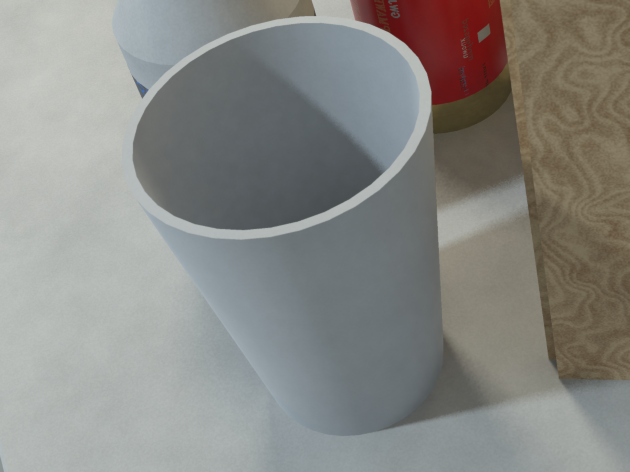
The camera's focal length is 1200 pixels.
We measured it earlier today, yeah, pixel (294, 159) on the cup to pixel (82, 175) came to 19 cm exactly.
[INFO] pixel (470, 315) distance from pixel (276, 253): 16.1 cm.
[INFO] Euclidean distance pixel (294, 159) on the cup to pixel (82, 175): 19 cm.
